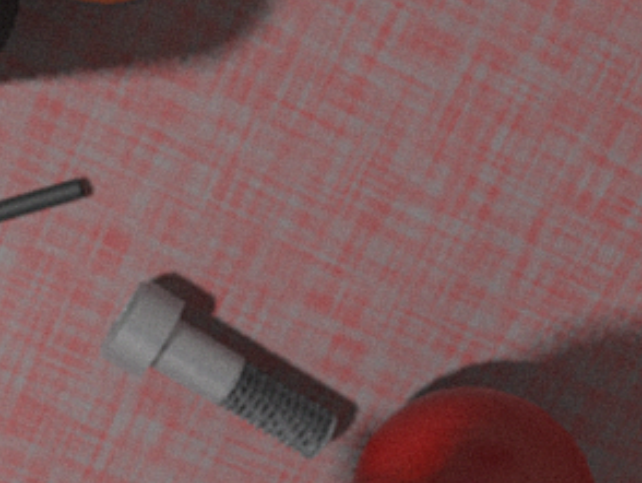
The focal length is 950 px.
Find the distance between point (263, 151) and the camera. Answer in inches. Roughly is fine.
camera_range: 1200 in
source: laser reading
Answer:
1200 in can't be right. It looks like about 10 in.
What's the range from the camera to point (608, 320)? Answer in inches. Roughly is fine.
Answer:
11 in
